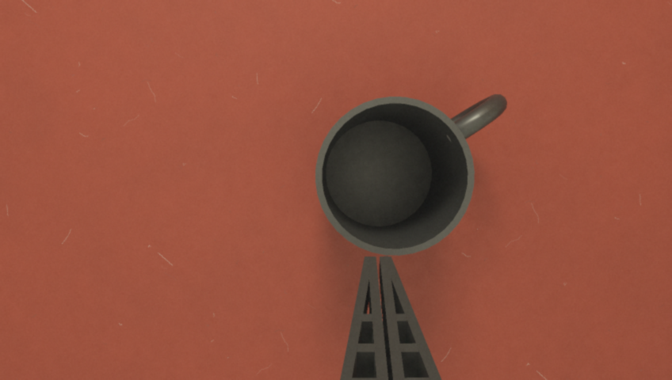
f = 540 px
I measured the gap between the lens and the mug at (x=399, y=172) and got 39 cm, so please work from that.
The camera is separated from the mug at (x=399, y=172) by 39 cm.
